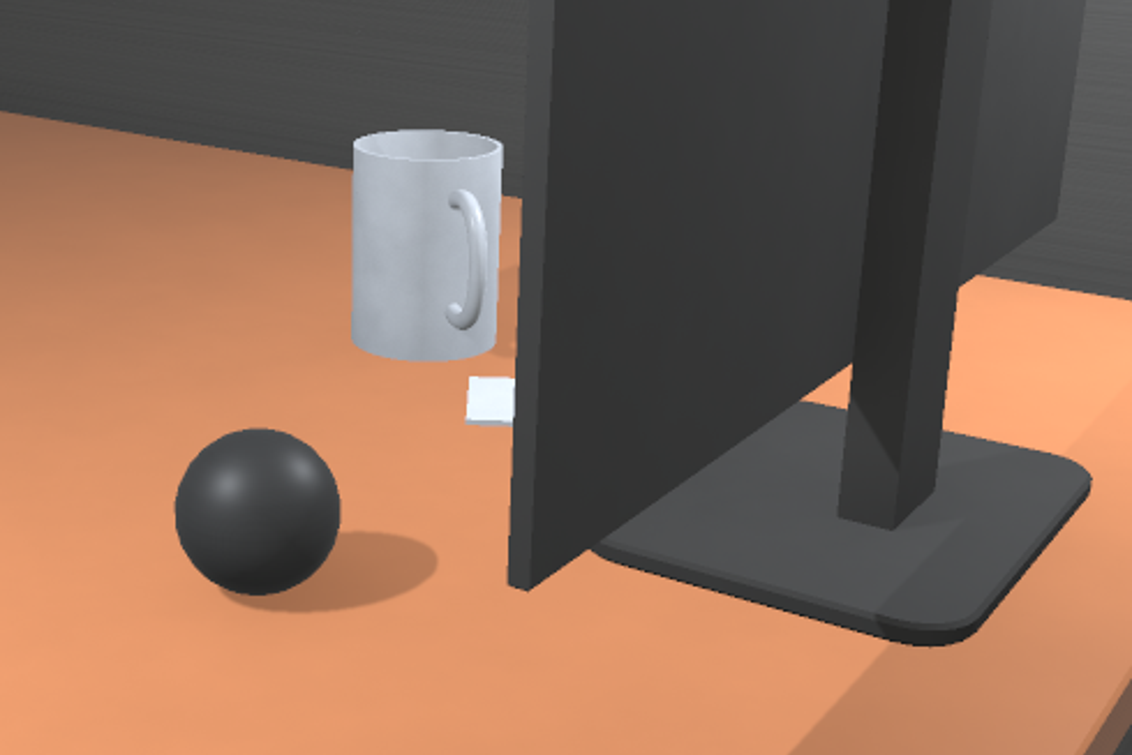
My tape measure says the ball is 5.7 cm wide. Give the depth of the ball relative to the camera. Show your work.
Real size: about 5.7 cm (your figure)
Endpoints: (176, 511), (340, 511)
Size in pixels = 340 - 176 = 164 px
Focal length: about 1790 px
Depth = focal length * real size / size in pixels = 1790 * 5.7 / 164 = 62.2 cm
